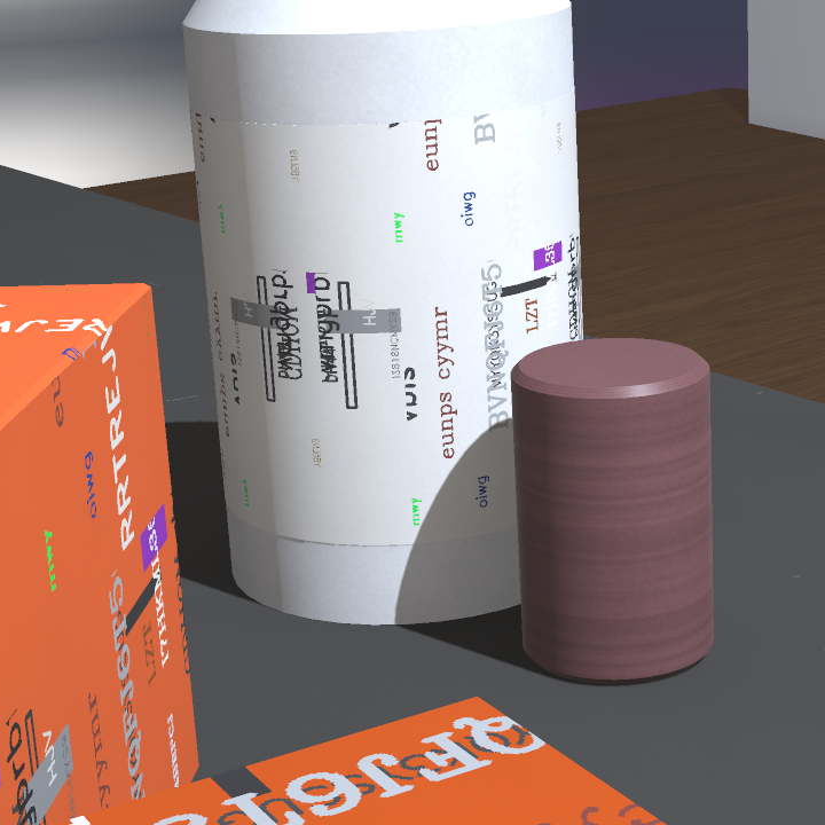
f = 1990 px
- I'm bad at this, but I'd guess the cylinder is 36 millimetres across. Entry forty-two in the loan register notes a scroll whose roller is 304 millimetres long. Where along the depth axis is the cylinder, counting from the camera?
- It's about 314 millimetres away.
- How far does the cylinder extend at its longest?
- Roughly 57 millimetres at its longest.
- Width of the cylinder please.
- Probably around 31 millimetres.
